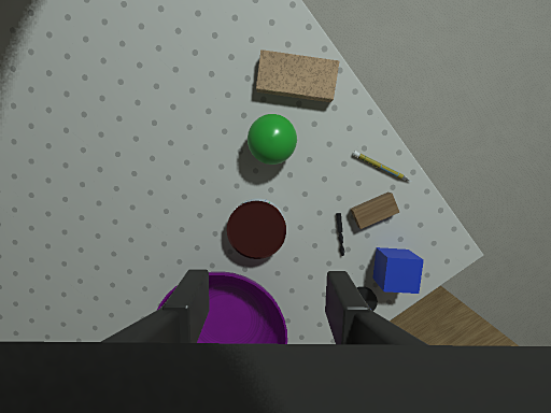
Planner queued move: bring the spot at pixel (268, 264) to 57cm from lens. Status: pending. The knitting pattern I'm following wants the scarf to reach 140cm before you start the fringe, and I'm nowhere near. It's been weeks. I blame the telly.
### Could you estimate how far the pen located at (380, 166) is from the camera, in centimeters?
44

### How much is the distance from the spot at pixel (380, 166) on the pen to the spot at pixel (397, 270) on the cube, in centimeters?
15

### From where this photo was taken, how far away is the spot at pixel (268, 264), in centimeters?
47

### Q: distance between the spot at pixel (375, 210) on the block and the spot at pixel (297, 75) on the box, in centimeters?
22

